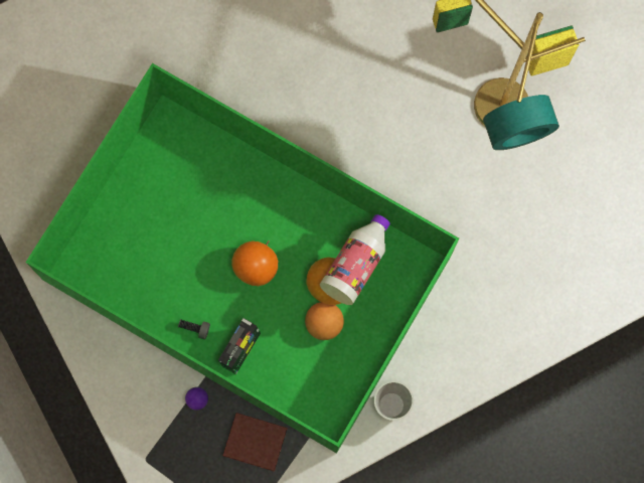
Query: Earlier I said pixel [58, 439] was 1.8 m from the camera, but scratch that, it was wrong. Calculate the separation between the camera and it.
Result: Its depth is about 3.62 m.
